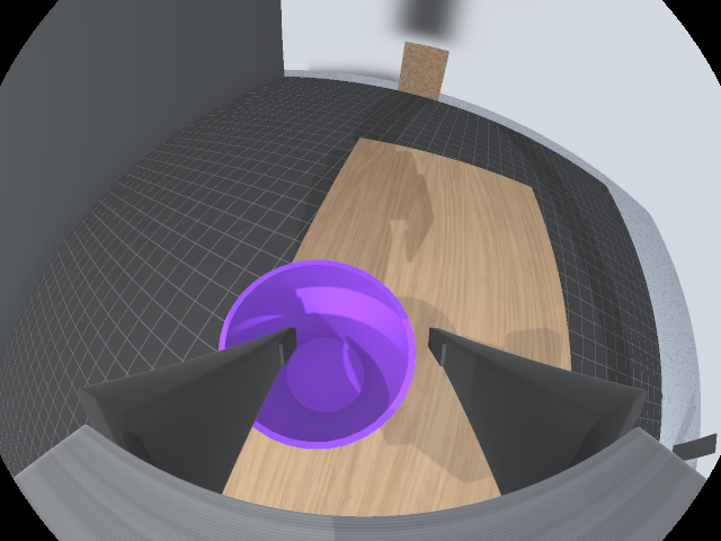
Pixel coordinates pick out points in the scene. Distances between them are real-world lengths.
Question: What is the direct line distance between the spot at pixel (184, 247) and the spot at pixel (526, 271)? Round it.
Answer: Around 36 cm, point to point.

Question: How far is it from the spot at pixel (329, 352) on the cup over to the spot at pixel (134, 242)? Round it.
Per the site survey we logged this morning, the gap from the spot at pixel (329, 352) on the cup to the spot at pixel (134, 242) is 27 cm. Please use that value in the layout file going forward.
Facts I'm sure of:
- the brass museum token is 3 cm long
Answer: I'll go with the given 27 cm.

